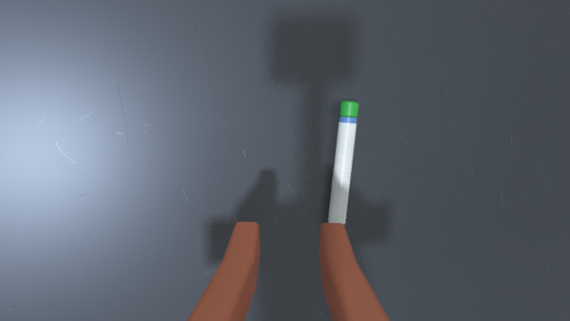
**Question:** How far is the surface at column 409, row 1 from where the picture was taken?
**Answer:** roughly 23 cm

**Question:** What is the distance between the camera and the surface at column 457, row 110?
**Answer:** roughly 25 cm

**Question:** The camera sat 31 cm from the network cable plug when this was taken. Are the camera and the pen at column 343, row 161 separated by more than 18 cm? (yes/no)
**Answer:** yes

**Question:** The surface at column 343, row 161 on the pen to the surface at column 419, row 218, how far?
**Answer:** roughly 8 cm

